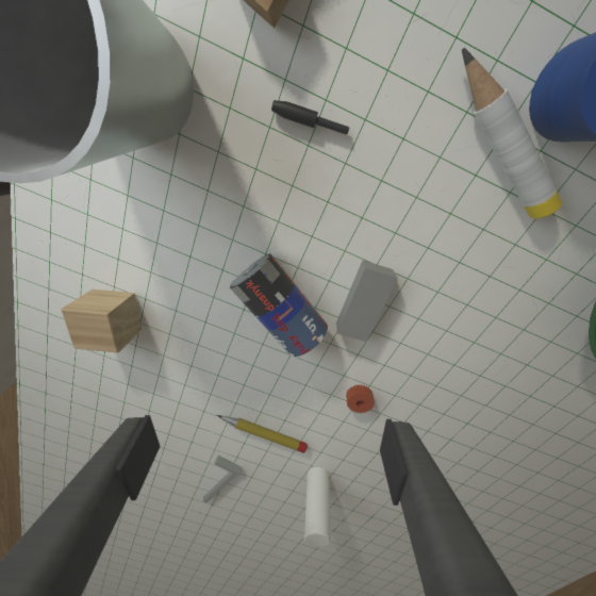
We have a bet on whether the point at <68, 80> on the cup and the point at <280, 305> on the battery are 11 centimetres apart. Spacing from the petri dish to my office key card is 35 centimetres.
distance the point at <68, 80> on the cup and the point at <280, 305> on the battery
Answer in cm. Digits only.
15.3

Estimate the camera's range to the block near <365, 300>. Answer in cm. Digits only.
19.2

